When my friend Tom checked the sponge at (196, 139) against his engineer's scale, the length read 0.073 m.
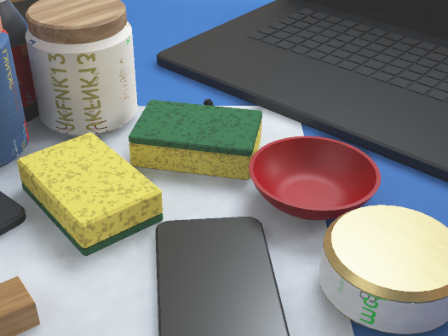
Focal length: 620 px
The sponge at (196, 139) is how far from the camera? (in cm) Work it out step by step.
Real size ≈ 7.3 cm (from the question)
Opposite edges: (132, 130), (258, 145)
Size in pixels = √((258 - 132)² + (145 - 130)²) = 127 px
Distance = focal length × real size / size in pixels = 620 × 7.3 / 127 = 35.6 cm
